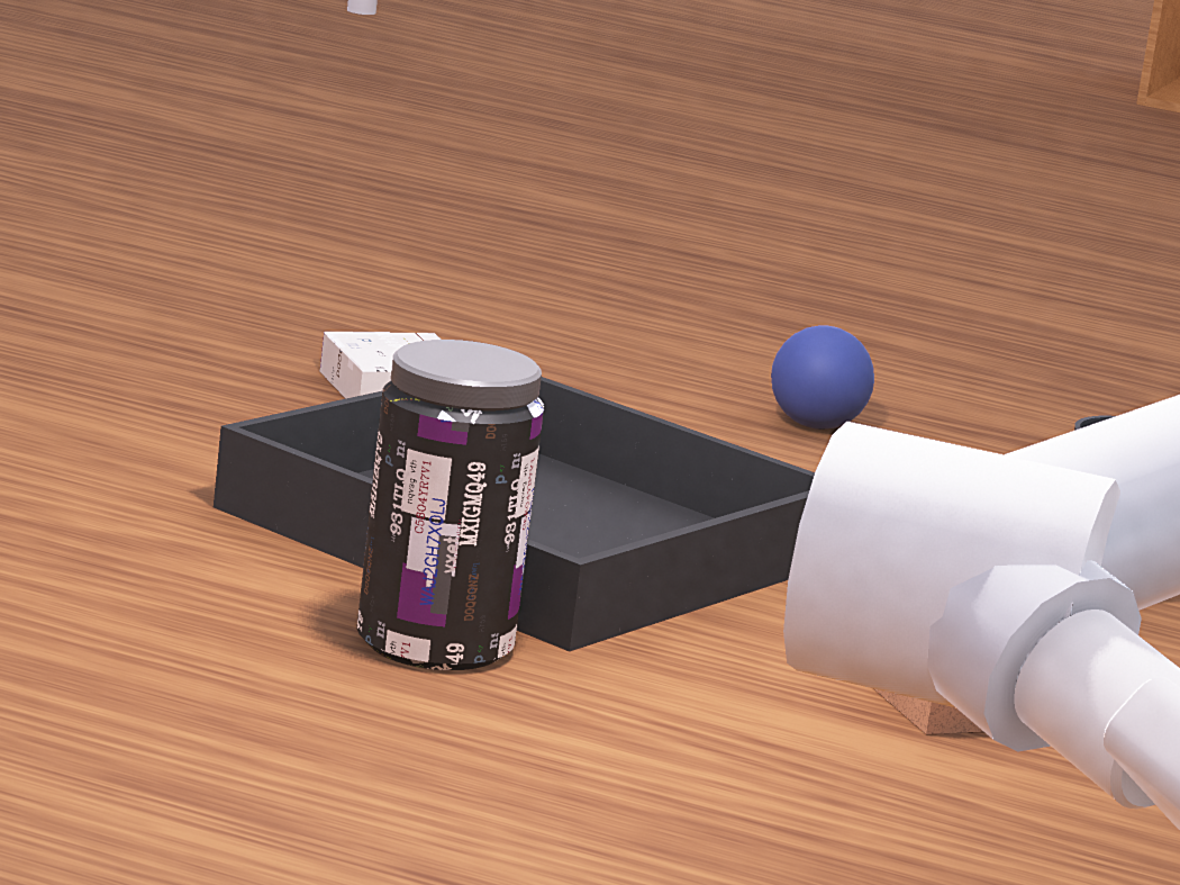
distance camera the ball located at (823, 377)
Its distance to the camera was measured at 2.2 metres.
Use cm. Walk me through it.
Distance ≈ 220.0 cm (from the question)
No estimate is needed, so the answer is 220.0 cm.
